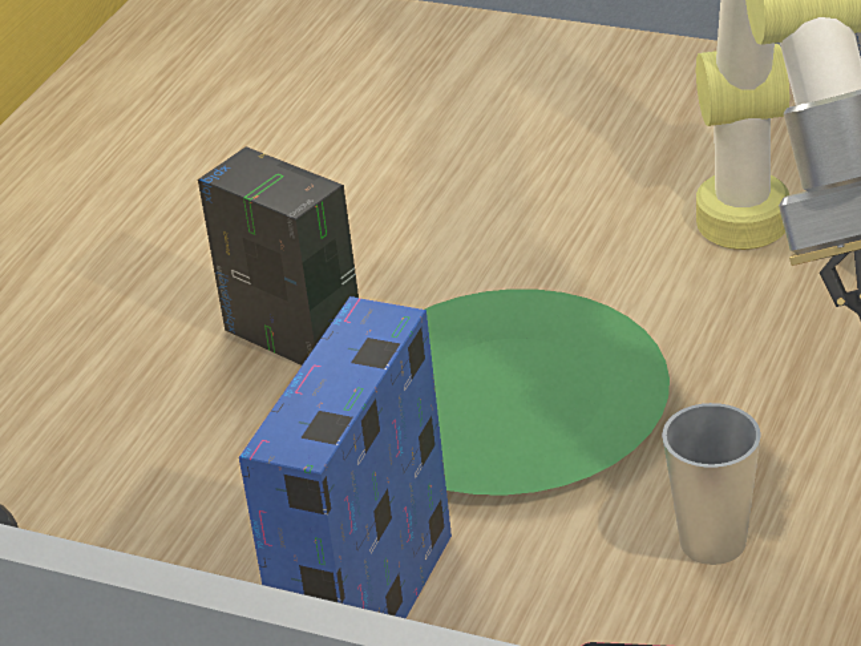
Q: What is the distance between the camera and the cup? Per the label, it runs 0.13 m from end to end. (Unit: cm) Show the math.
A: Physical size ~ 13.0 cm (your figure)
Endpoints: (706, 403), (732, 560)
Size in pixels = sqrt((732 - 706)**2 + (560 - 403)**2) = 159 px
Focal length ~ 2180 px
Depth = focal length * physical size / size in pixels = 2180 * 13.0 / 159 = 178.2 cm
